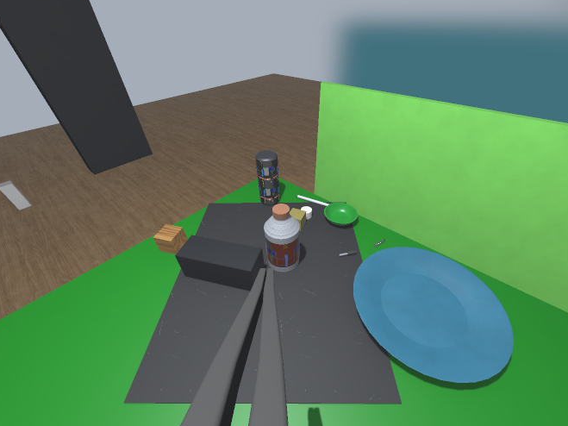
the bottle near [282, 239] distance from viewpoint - 42 centimetres
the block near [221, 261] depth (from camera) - 43 centimetres
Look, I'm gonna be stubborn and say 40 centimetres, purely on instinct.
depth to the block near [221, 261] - 43 centimetres
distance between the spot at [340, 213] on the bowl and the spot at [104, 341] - 52 centimetres
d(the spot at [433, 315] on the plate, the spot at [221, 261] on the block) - 37 centimetres
